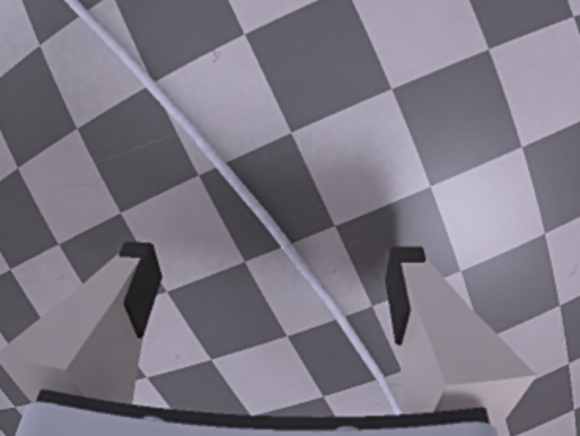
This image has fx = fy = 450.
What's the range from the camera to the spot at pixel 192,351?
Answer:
0.156 meters
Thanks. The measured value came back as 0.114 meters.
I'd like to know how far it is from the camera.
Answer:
0.114 meters
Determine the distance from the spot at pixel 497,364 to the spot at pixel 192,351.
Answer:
0.082 meters
